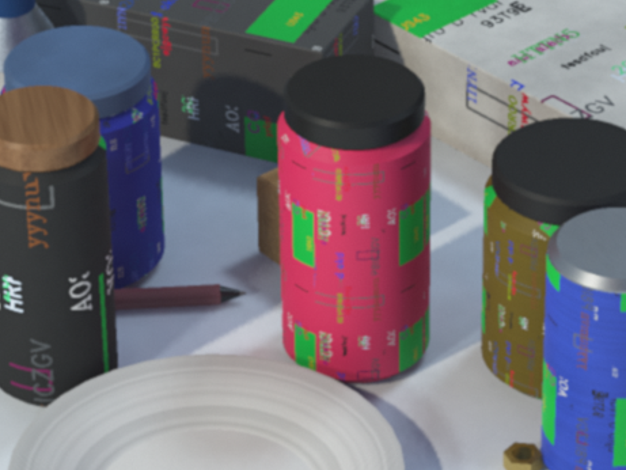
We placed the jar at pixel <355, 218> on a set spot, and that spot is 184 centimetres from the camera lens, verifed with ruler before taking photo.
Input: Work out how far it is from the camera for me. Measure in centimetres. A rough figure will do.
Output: 184 centimetres
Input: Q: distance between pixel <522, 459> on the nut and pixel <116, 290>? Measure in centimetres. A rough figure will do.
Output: 28 centimetres
